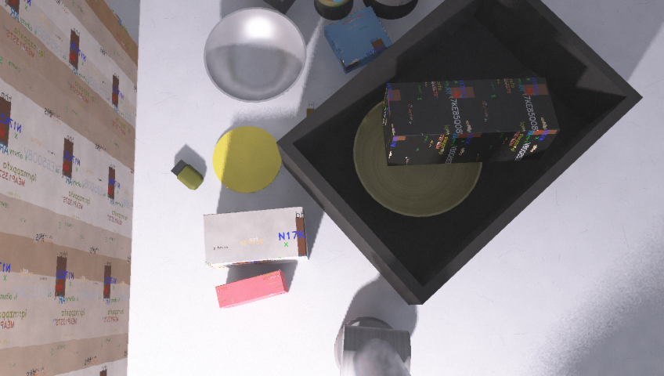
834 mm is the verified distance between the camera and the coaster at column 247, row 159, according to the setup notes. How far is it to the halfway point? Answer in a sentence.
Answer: That comes to 417 mm.
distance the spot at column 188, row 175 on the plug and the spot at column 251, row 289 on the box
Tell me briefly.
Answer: 200 mm
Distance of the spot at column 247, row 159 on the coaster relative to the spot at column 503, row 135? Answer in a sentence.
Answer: I get 361 mm.
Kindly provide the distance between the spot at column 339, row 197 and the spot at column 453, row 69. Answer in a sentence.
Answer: I get 307 mm.
